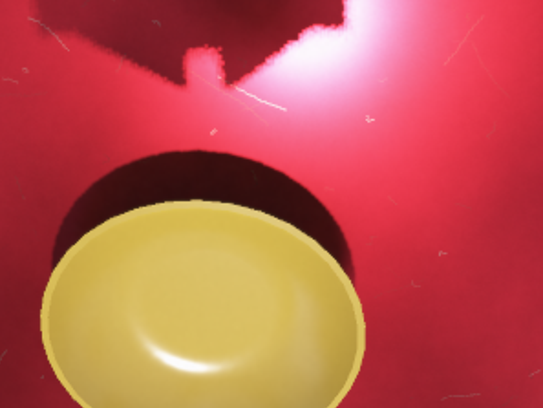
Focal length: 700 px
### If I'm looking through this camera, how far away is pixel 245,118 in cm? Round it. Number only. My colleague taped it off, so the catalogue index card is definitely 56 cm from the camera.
27

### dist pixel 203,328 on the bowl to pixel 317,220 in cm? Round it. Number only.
7

